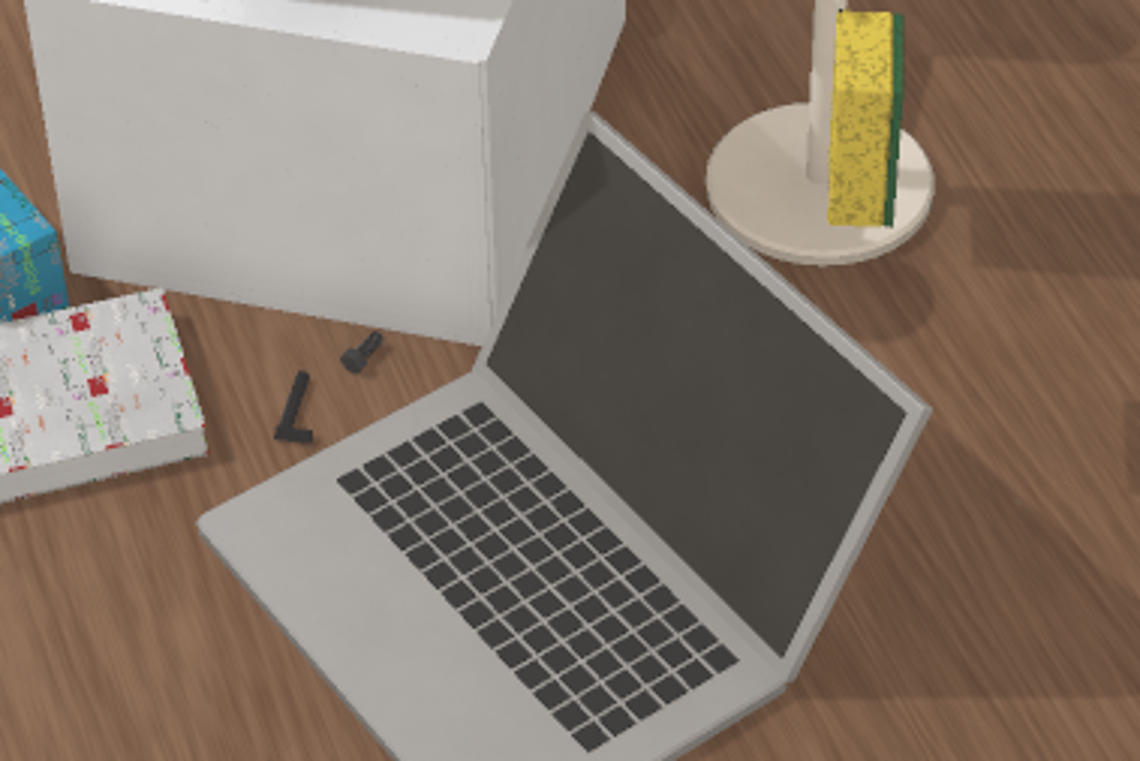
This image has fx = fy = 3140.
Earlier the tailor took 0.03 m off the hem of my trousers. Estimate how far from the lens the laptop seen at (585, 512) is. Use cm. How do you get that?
Real size: about 35.6 cm
Opposite edges: (371, 731), (793, 286)
Size in pixels = sqrt((793 - 371)^2 + (731 - 286)^2) = 613 px
Distance = focal length * real size / size in pixels = 3140 * 35.6 / 613 = 182.4 cm
